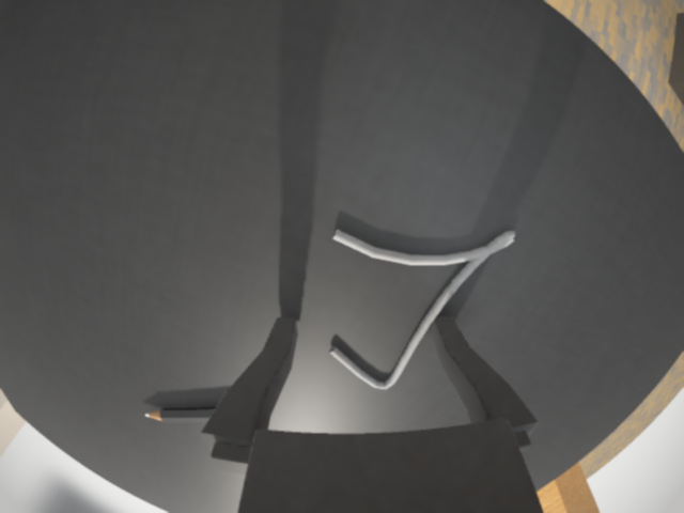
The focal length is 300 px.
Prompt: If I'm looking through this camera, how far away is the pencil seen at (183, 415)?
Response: 16.4 cm

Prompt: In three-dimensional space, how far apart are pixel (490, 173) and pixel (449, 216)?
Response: 2.4 cm

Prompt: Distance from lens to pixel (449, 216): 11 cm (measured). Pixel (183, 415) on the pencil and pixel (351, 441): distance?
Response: 16.7 cm

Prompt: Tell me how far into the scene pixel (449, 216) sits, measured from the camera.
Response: 11 cm

